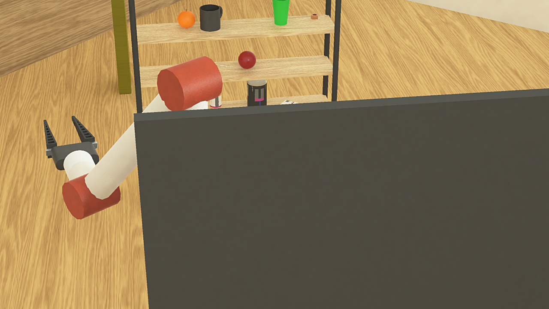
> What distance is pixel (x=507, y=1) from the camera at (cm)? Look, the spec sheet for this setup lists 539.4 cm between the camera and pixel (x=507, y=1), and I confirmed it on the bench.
539.4 cm
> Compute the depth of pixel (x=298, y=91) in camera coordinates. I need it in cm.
about 460 cm
